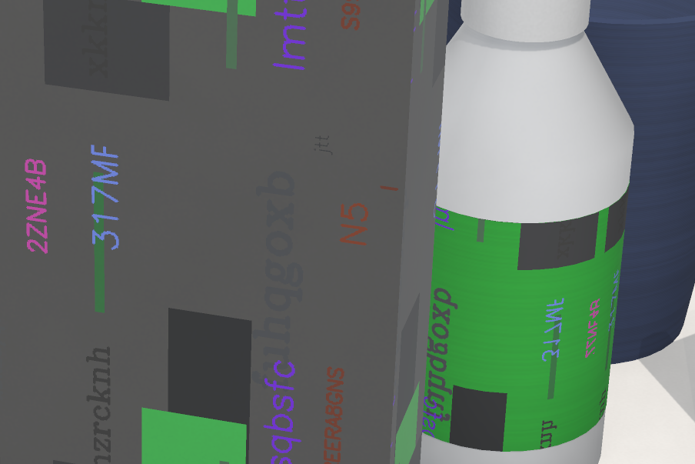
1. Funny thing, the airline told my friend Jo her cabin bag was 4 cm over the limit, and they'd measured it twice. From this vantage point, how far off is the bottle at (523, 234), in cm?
56.2 cm
